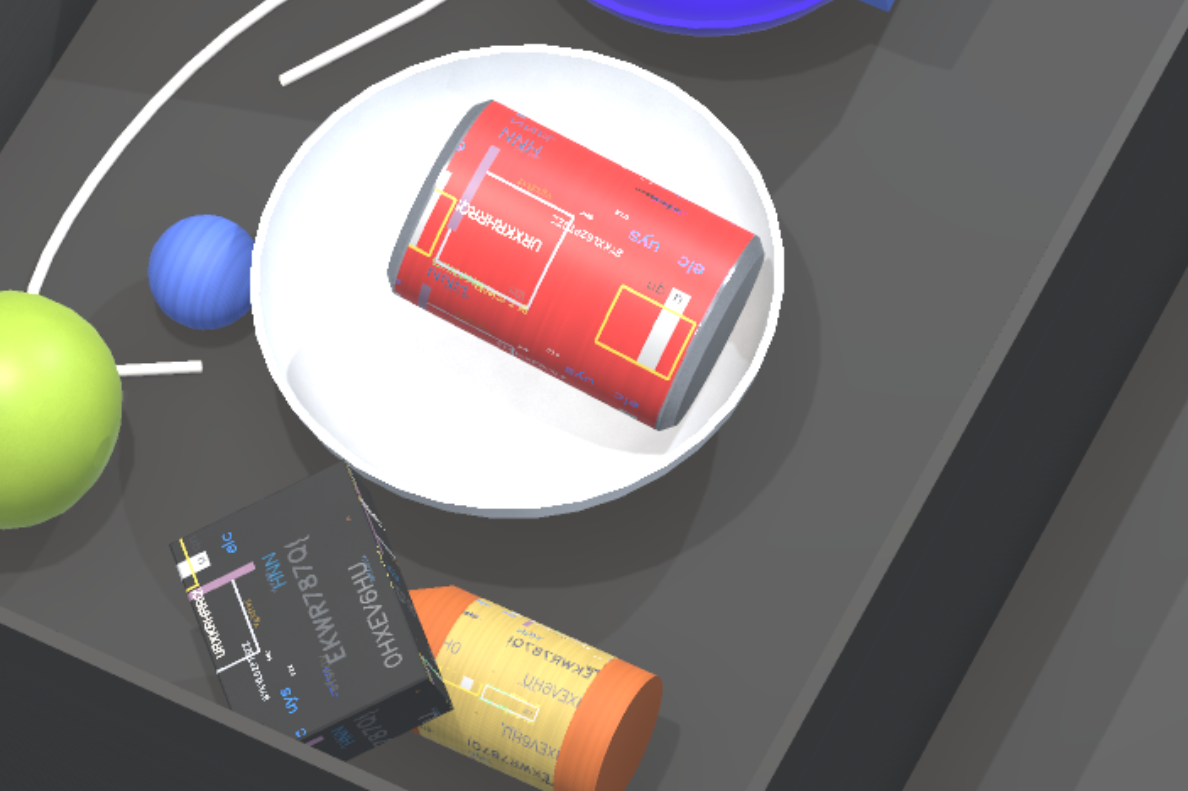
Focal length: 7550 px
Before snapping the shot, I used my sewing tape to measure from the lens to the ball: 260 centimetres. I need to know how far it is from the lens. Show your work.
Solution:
Distance ≈ 260.0 cm (as stated)
No estimate is needed, so the answer is 260.0 cm.
